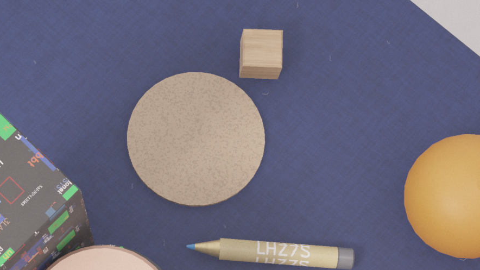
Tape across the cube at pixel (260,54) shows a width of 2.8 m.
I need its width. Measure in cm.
About 2.8 centimetres, going by the photo. Is 2.8 m a typo?
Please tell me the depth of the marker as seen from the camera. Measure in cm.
~70.4 centimetres
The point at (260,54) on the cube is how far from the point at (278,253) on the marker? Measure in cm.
~13.4 centimetres
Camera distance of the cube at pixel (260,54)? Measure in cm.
~71.6 centimetres
